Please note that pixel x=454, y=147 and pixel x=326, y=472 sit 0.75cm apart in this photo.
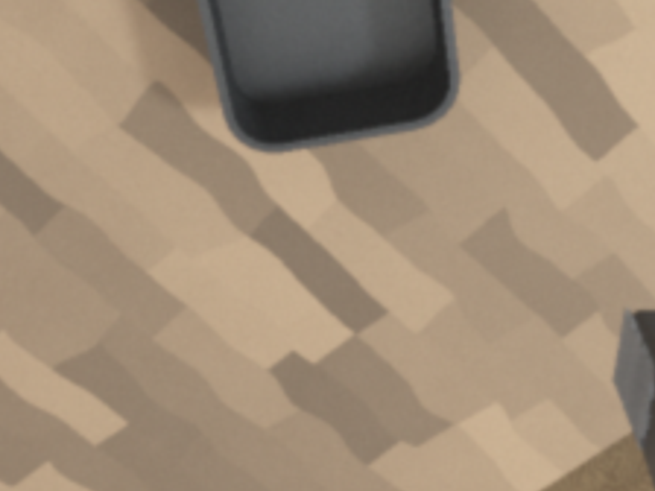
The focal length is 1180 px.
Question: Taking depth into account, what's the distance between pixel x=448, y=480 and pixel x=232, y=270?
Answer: 15cm

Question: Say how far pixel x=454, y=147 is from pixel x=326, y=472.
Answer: About 17cm, going by the photo. Is 0.75cm a typo?

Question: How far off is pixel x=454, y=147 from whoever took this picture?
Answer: 45.5cm

